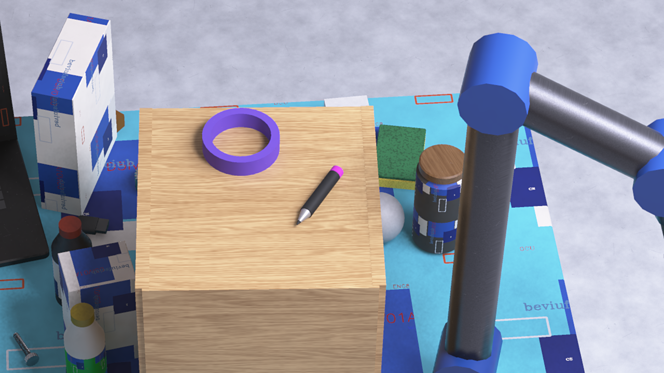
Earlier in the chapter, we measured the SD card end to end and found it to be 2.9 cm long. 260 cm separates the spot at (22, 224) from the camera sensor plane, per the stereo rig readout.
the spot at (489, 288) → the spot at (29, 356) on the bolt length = 50 cm.
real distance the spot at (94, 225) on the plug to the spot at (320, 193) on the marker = 38 cm.
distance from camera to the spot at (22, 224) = 260 cm.
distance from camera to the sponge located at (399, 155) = 267 cm.
